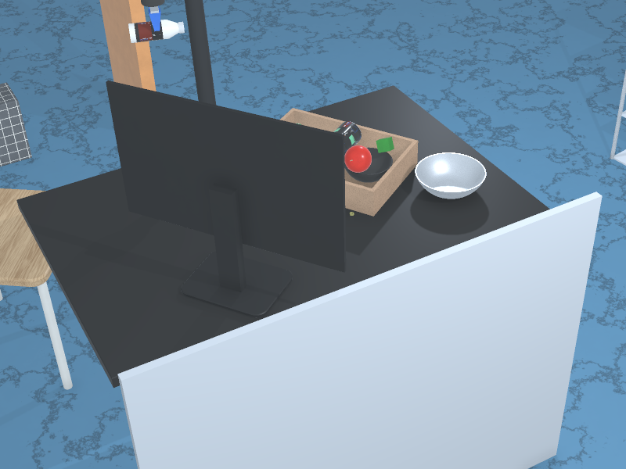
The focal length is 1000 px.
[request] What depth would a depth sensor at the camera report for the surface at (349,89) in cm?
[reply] Approximately 457 cm
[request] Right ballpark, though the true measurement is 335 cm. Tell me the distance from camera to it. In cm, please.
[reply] 335 cm
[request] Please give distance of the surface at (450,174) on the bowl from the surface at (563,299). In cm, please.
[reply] Approximately 32 cm
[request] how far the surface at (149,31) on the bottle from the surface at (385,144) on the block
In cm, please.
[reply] Approximately 51 cm
